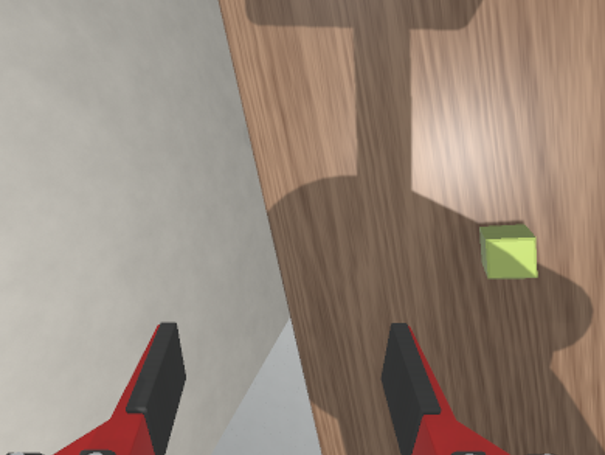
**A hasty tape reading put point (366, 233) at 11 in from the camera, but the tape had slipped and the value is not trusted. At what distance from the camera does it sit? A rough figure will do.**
about 7 in

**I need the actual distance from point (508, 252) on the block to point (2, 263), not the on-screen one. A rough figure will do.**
about 17 in

